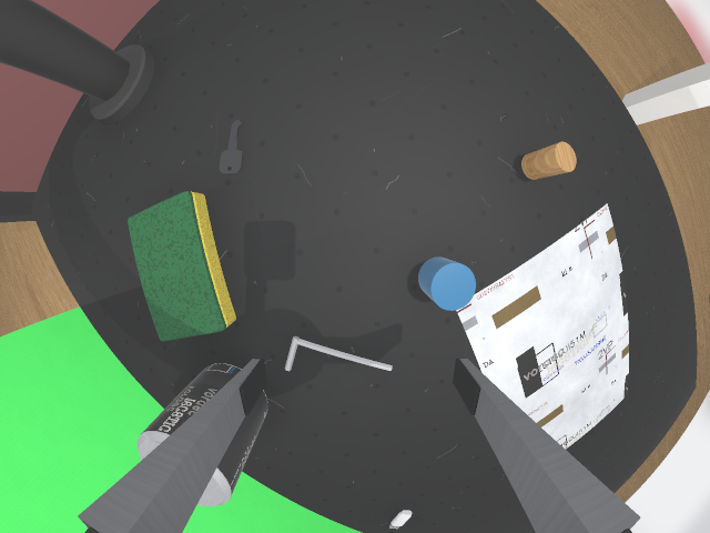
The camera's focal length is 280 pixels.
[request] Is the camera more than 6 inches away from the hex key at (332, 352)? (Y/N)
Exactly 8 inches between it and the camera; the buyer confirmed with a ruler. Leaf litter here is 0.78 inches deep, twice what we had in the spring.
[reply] Y.
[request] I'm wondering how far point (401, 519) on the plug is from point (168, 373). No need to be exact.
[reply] Roughly 12 inches.
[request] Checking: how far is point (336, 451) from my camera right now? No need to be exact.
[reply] Roughly 9 inches.
